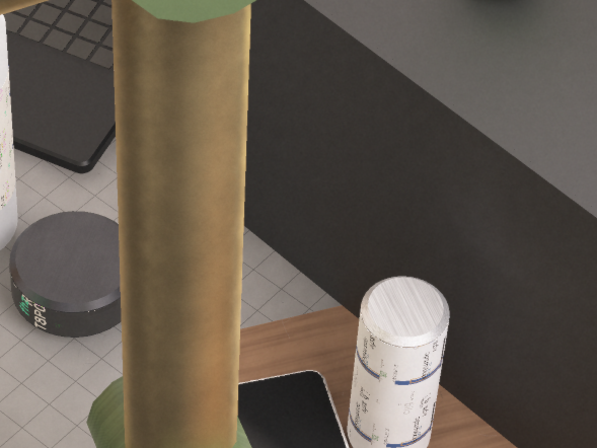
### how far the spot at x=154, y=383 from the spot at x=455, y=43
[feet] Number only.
1

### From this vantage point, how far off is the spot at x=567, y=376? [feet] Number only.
4.8

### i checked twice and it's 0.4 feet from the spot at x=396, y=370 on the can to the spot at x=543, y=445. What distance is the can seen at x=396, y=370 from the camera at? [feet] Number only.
4.5

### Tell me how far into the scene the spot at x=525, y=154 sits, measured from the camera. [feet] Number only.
4.2

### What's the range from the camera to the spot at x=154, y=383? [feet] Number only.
3.9

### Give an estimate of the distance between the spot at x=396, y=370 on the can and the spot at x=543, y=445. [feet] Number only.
0.4

